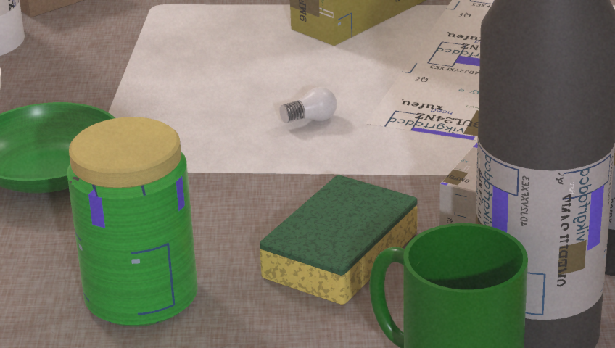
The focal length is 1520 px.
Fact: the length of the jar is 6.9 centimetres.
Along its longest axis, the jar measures 6.9 centimetres.
